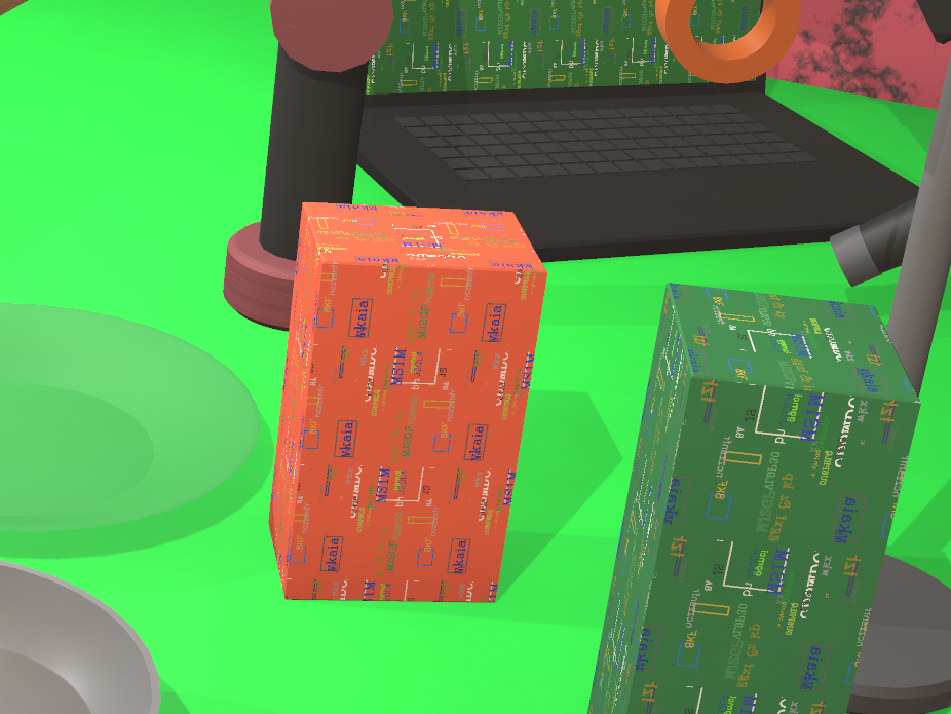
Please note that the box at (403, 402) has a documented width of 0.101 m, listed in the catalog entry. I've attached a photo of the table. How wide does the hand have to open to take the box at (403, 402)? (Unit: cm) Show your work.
Real size ≈ 10.1 cm, as given
Answer: 10.1 cm
